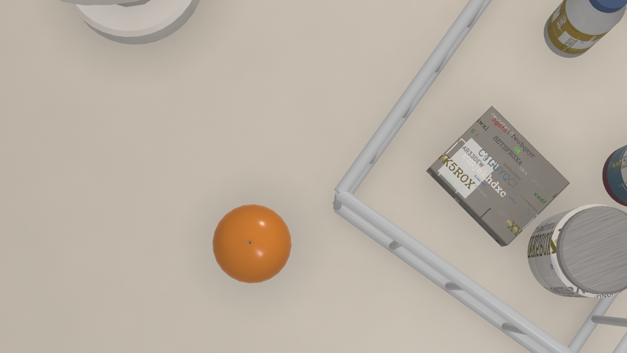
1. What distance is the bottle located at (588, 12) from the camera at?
Approximately 0.771 m.
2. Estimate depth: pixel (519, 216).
Approximately 0.835 m.
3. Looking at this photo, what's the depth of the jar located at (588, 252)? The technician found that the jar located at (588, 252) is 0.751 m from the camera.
0.751 m.
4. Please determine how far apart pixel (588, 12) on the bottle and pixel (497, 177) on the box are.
Approximately 0.148 m.
